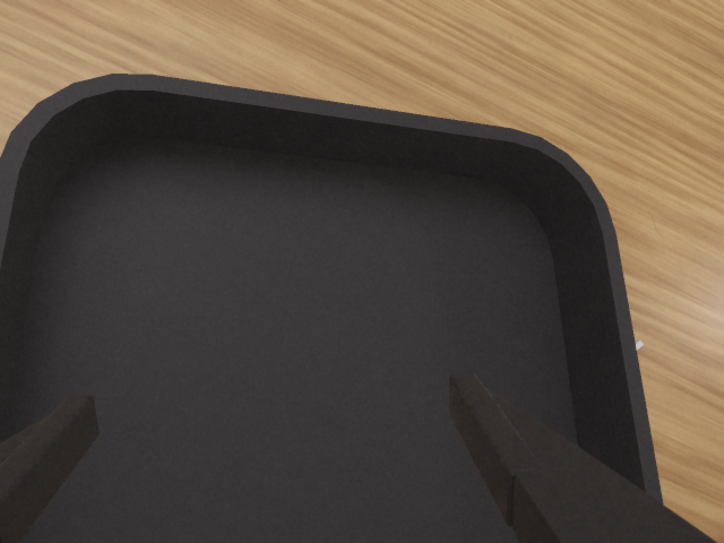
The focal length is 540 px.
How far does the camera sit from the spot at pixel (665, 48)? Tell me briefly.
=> Along the camera's viewing axis, the spot at pixel (665, 48) is 381 mm out.
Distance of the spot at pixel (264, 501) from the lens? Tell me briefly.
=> The distance between the lens and the spot at pixel (264, 501) is 217 mm.
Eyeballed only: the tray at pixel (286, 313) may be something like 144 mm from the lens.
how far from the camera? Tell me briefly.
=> The distance between the lens and the tray at pixel (286, 313) is 243 mm.
